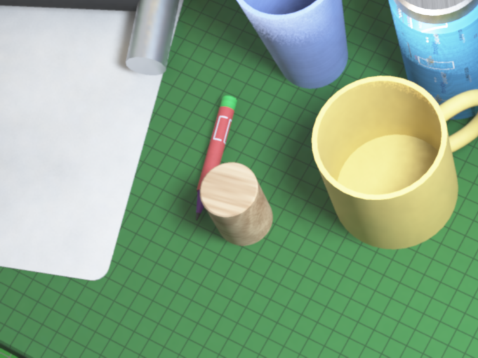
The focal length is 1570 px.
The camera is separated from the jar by 87.9 centimeters.
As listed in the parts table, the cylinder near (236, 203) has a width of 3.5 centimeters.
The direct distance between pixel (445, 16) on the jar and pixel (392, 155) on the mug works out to 14.2 centimeters.
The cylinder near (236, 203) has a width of 3.5 centimeters.
